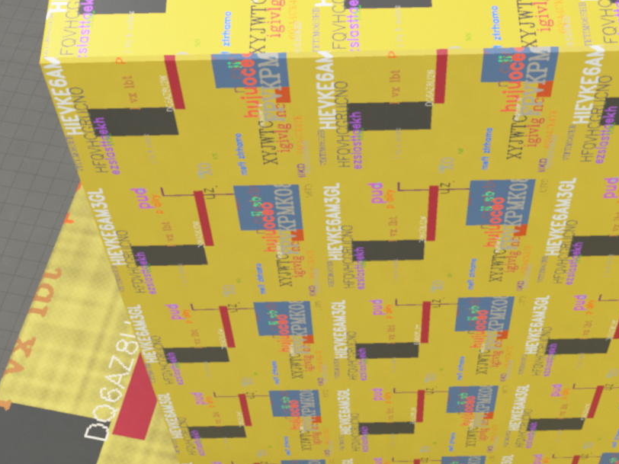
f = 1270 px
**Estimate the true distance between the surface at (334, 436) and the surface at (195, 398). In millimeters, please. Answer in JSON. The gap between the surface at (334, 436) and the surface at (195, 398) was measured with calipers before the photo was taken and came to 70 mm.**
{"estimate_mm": 70}

